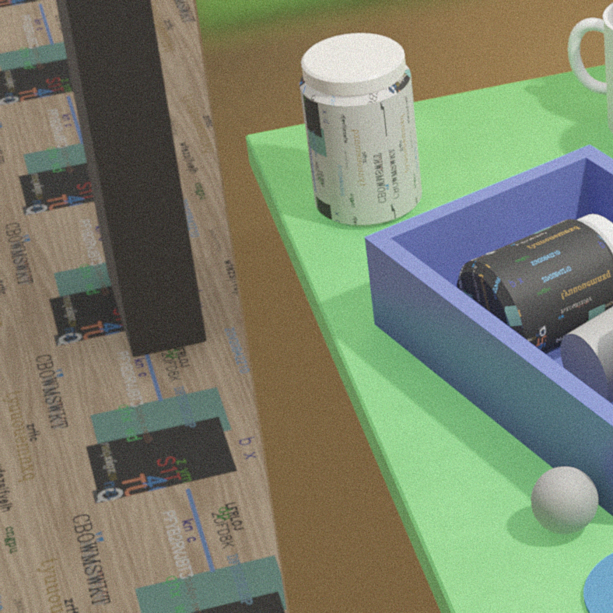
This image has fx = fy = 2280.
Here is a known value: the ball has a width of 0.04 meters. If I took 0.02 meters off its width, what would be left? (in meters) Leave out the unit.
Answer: 0.02
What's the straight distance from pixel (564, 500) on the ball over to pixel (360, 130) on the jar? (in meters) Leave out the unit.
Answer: 0.4
